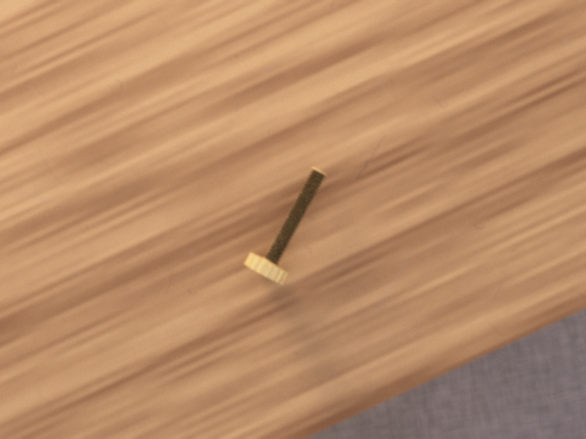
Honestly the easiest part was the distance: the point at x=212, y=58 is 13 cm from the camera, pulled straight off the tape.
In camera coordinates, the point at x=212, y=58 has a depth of 13 cm.
